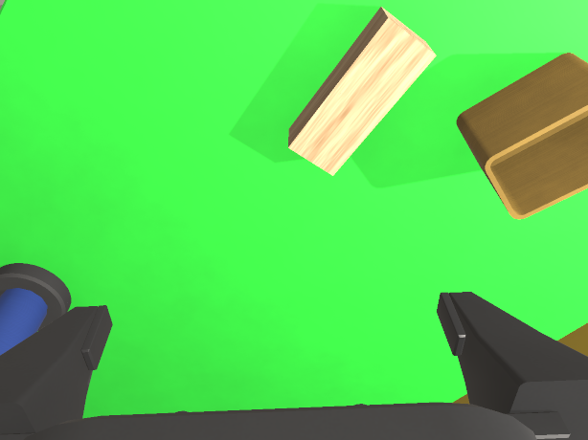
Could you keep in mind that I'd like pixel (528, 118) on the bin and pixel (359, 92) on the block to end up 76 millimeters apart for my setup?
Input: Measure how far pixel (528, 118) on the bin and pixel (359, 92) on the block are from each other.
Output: 130 millimeters
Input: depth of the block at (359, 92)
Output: 395 millimeters
